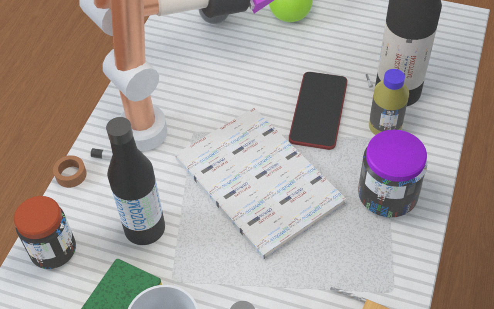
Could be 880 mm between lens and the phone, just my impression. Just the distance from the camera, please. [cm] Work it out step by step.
Physical size ≈ 7.4 cm
Endpoints: (296, 106), (341, 114)
Size in the image = √((341 - 296)² + (114 - 106)²) = 46 px
Focal length ≈ 740 px
Depth = focal length · physical size / size in the image = 740 · 7.4 / 46 = 119.0 cm
